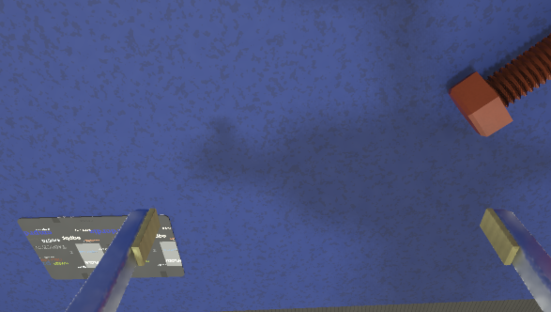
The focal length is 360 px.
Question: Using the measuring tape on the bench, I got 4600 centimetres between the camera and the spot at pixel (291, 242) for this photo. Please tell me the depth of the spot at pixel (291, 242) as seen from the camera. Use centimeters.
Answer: I think there's been a mix-up: it looks like 22 centimetres, not 4600 centimetres.

